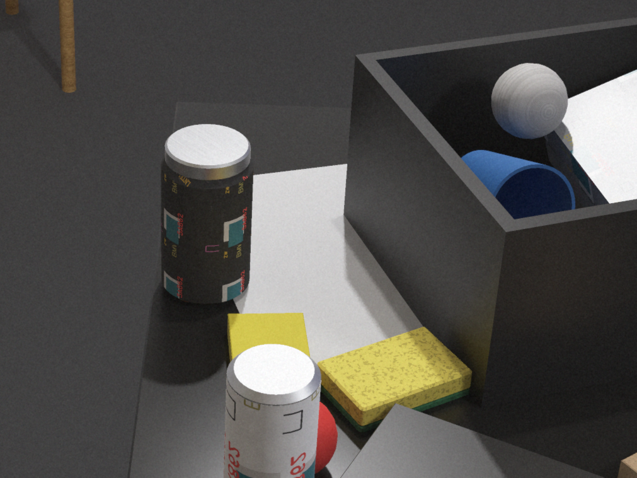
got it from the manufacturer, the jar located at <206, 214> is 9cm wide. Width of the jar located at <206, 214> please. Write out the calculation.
Physical size ≈ 9.0 cm (your figure)
No estimate is needed, so the answer is 9.0 cm.
